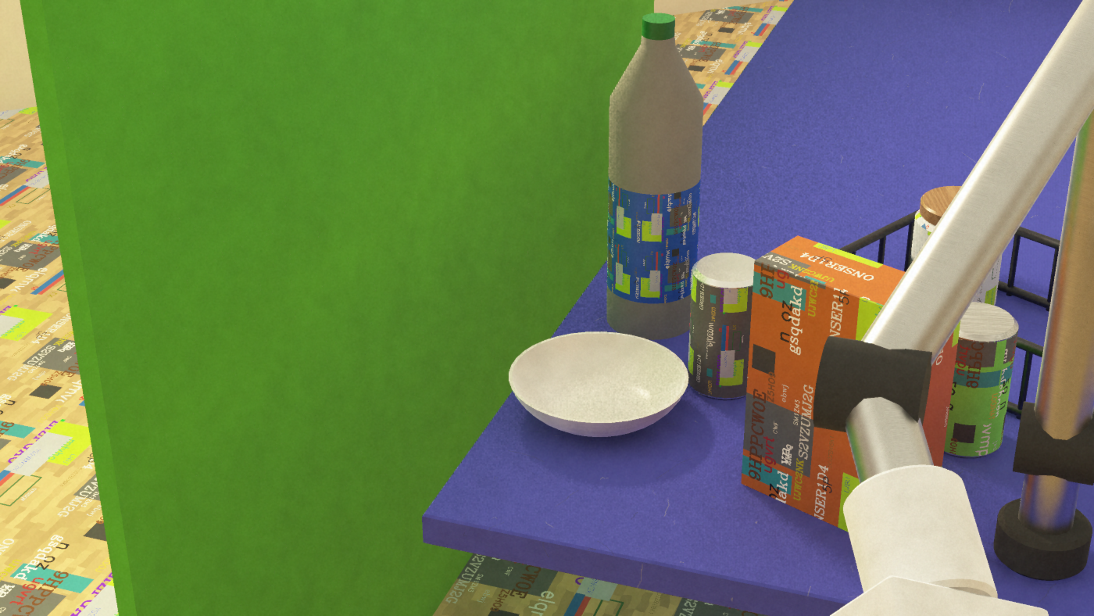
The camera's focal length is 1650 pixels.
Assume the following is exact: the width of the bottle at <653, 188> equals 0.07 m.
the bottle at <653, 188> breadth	0.07 m
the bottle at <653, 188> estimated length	0.26 m
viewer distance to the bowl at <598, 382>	1.25 m
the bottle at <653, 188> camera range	1.25 m
